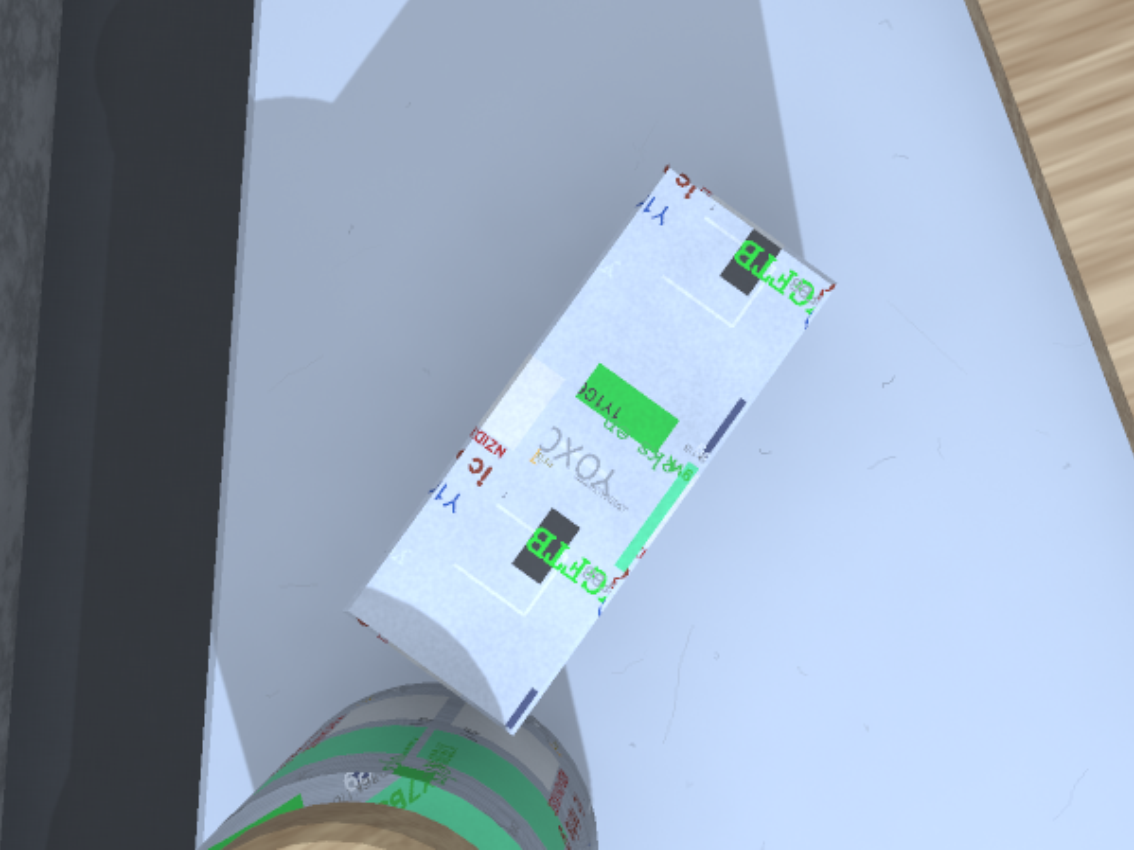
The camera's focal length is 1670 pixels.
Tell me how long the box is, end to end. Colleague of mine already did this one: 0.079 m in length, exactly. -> 0.079 m.
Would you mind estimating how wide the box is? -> 0.03 m.
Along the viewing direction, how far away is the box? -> 0.238 m.
